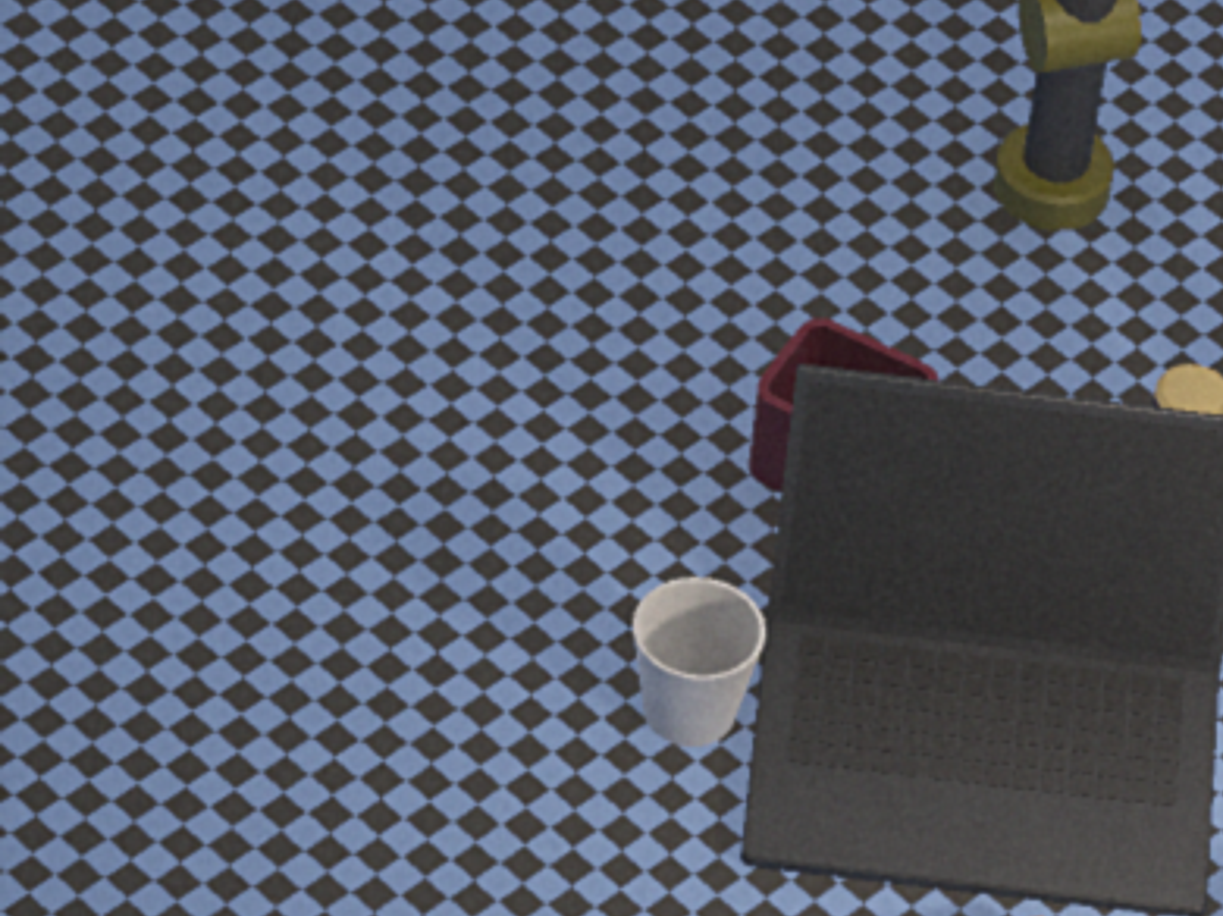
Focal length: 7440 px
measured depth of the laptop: 5.08 m
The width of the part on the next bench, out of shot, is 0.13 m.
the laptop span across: 0.31 m
